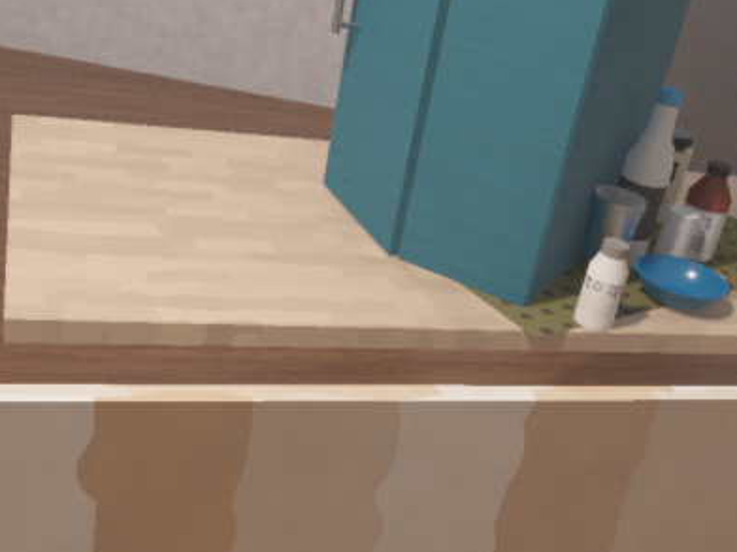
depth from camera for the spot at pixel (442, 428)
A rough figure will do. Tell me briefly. Maybe 82 centimetres.
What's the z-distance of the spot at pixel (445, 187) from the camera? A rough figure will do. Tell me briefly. 125 centimetres.
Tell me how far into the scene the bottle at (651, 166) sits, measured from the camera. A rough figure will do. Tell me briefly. 134 centimetres or so.
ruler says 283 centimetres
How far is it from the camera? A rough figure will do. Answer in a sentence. The camera is 283 centimetres from the bottle at (651, 166).
